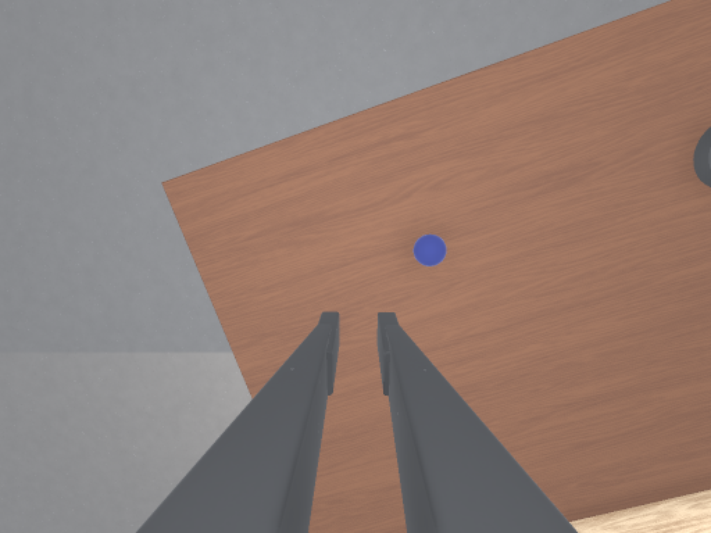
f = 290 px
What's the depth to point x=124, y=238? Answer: 132 cm
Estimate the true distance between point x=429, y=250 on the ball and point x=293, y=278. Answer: 19 cm
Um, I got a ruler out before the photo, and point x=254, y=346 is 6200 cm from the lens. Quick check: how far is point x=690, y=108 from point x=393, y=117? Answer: 38 cm
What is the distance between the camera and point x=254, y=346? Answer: I think there's been a mix-up: it looks like 43 cm, not 6200 cm.
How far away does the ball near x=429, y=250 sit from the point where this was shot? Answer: 36 cm
